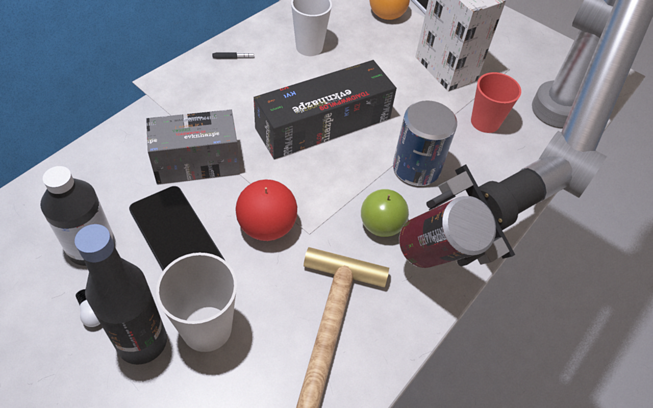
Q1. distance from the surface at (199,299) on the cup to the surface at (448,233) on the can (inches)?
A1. 12.4 in

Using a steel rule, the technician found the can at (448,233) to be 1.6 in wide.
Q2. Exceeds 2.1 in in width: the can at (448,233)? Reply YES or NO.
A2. NO

